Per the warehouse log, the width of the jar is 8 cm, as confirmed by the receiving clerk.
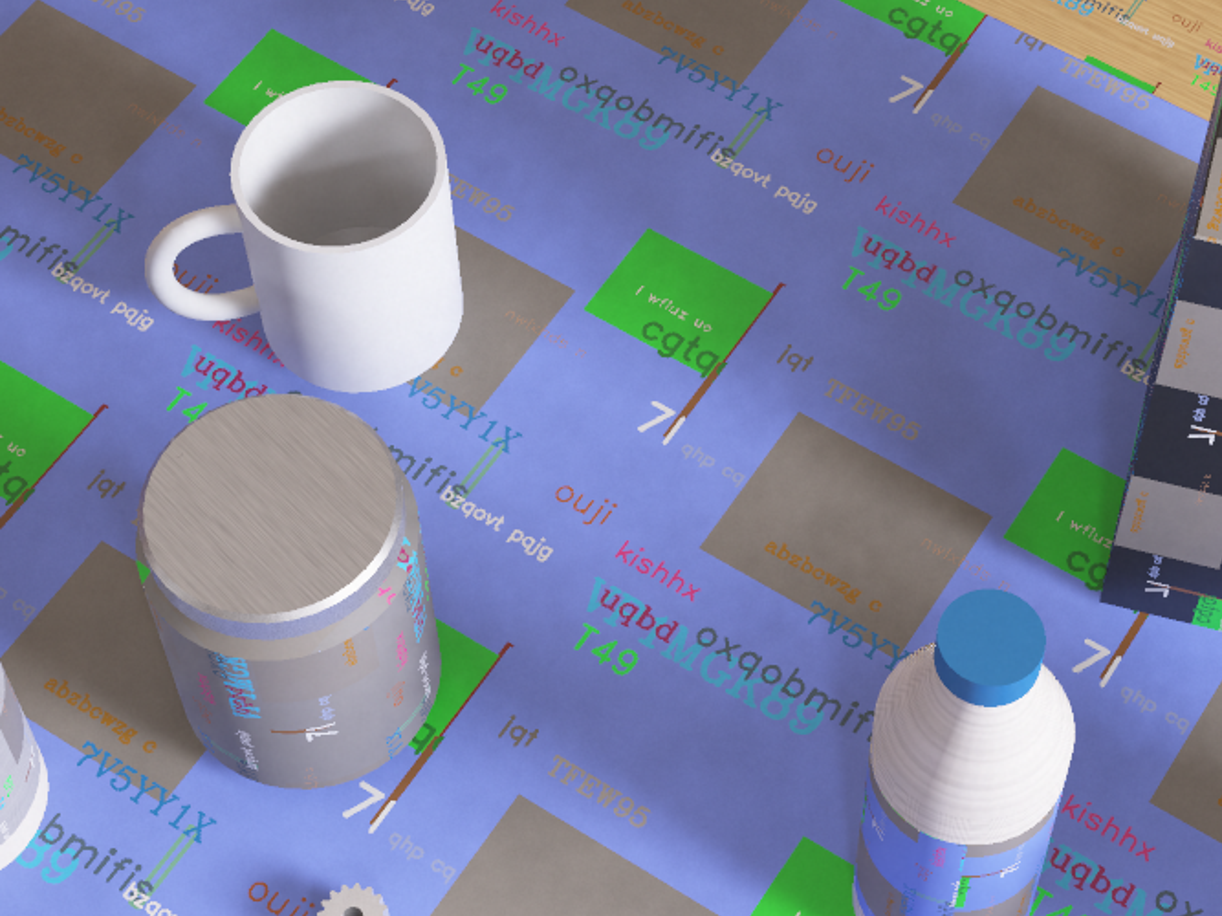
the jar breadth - 8 cm.
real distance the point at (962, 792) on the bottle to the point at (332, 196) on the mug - 35 cm.
